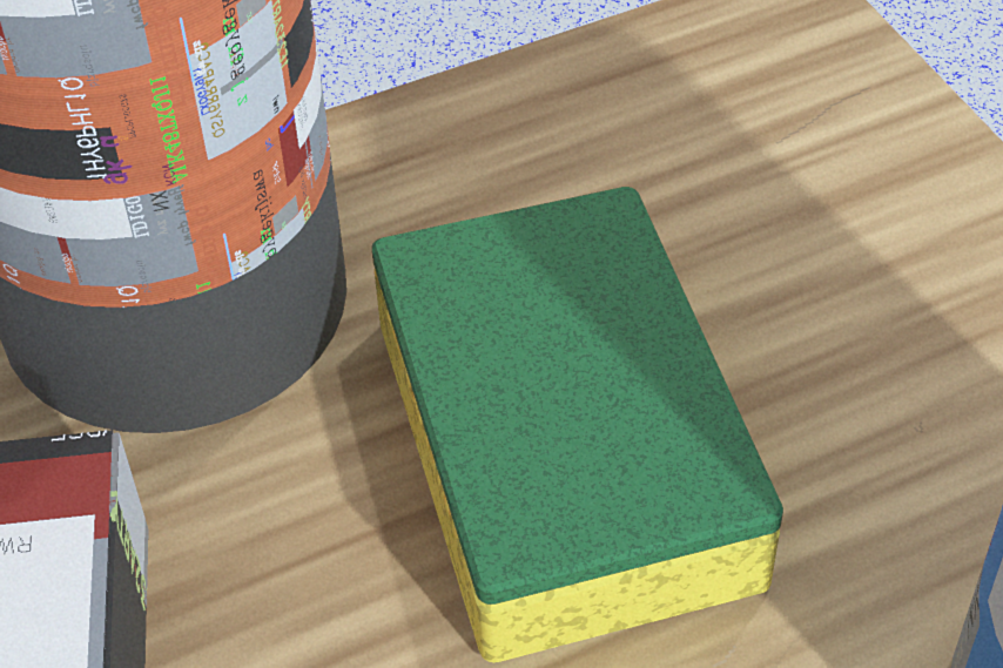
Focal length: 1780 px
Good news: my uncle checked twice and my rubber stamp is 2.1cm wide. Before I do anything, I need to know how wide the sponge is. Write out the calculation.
Depth ≈ 34.7 cm
Edge pixels: (422, 460), (719, 370)
Apparent span = √((719 − 422)² + (460 − 370)²) = 310 px
Real span = depth × apparent span ÷ focal length = 34.7 × 310 ÷ 1780 = 6.0 cm
